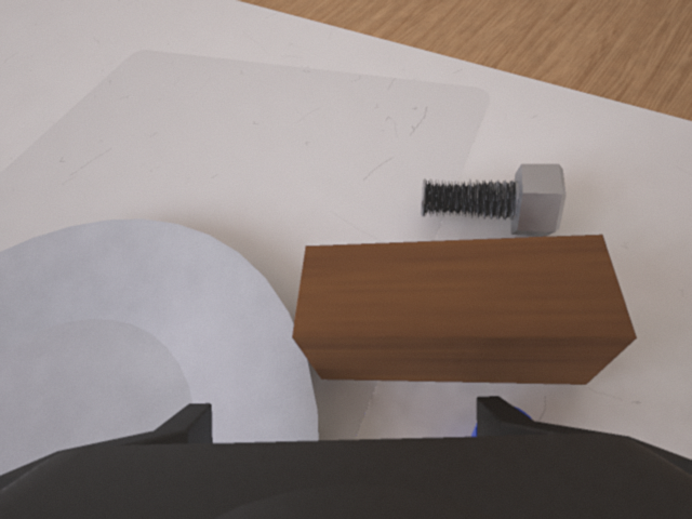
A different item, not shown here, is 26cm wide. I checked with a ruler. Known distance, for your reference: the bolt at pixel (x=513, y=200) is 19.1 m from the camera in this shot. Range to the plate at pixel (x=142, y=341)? 20.5cm
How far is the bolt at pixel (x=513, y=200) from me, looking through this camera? That 19.1 m doesn't fit this picture. I'd estimate 19.1cm.
